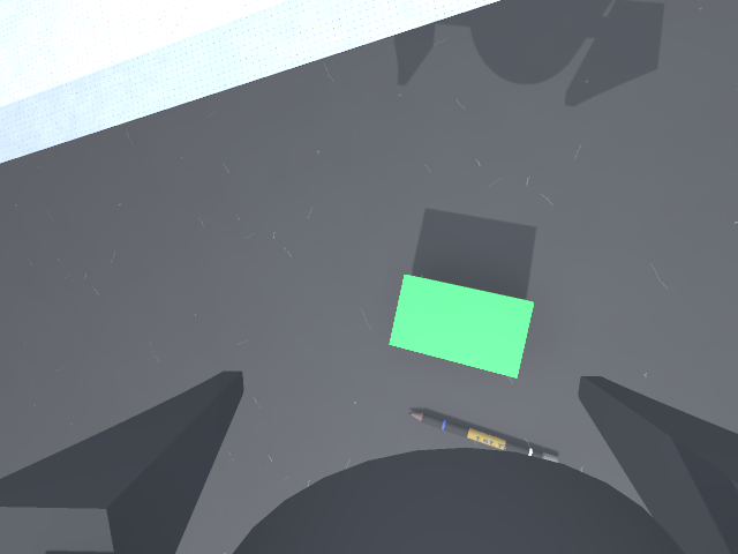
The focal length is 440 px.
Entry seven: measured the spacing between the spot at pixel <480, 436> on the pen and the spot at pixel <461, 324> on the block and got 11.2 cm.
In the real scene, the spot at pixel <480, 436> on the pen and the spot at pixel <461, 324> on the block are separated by 11.2 cm, point to point.
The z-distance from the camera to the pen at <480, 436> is 34.2 cm.
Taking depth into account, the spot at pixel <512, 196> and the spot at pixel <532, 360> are 12.9 cm apart.
